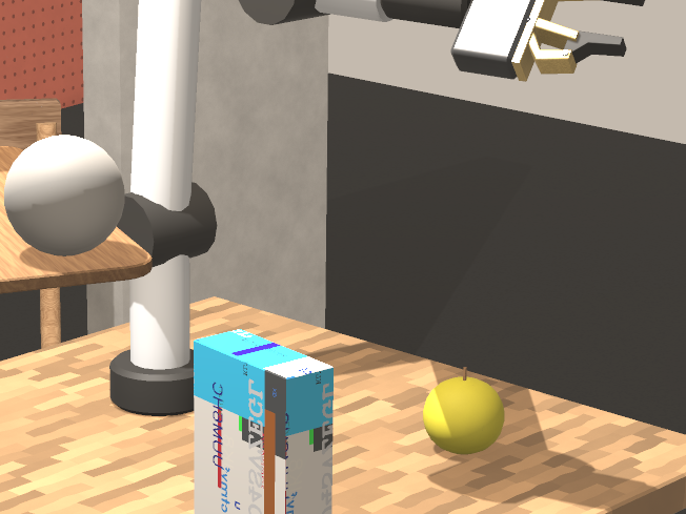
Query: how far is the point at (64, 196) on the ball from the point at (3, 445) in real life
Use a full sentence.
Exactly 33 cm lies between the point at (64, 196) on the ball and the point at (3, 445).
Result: The direct distance between the point at (64, 196) on the ball and the point at (3, 445) works out to 33 cm.
